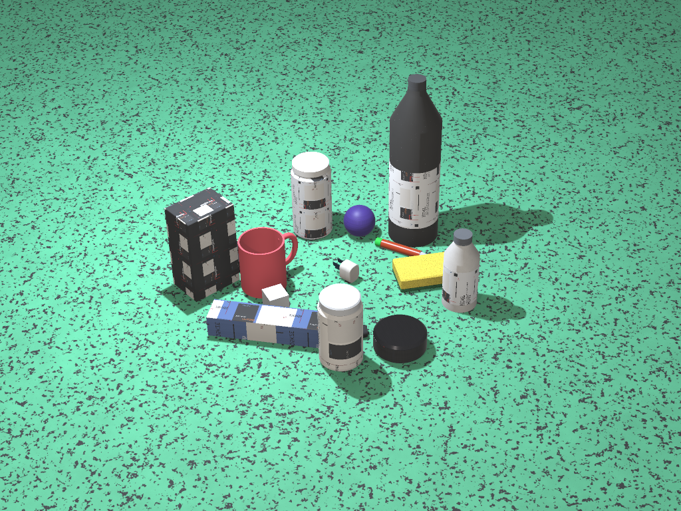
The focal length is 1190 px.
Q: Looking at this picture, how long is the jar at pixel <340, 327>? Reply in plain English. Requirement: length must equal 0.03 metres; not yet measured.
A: I'd say 0.14 metres.
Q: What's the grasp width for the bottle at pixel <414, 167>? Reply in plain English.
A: Close to 0.09 metres.
